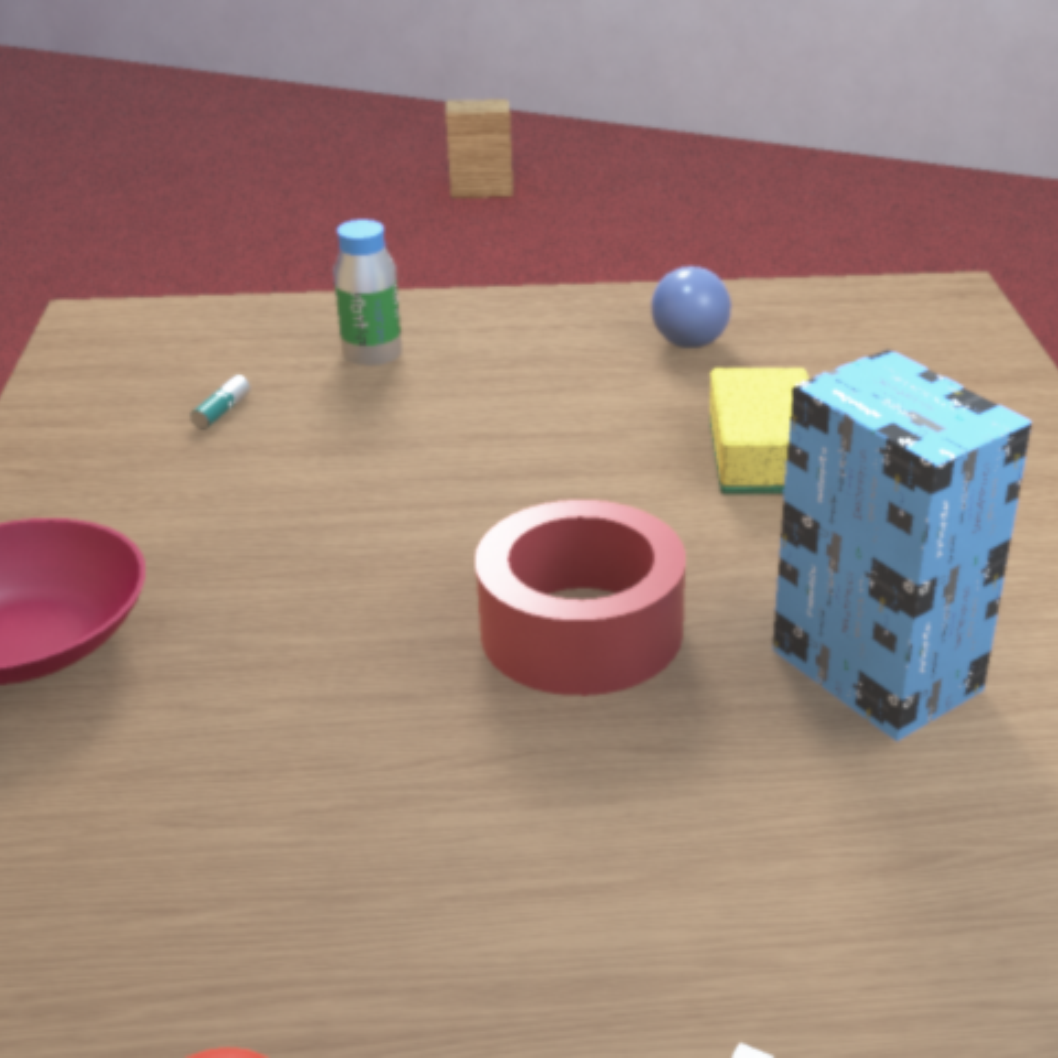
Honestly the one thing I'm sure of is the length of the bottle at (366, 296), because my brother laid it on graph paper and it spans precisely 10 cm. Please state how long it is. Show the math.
Physical span = 10.0 cm, as given
So the length is 10.0 cm.
